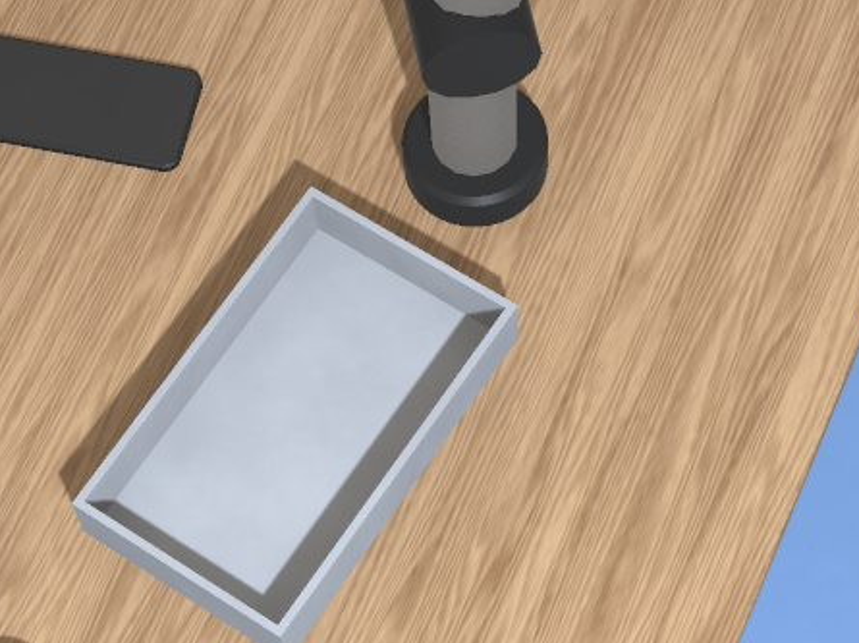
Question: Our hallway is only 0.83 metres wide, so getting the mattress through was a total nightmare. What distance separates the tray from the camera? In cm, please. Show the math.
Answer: Actual size ≈ 15.2 cm
Opposite edges: (194, 342), (406, 494)
Size in the image = √((406 − 194)² + (494 − 342)²) = 261 px
Focal length ≈ 2770 px
Depth = focal length × actual size ÷ size in the image = 2770 × 15.2 ÷ 261 = 161.3 cm
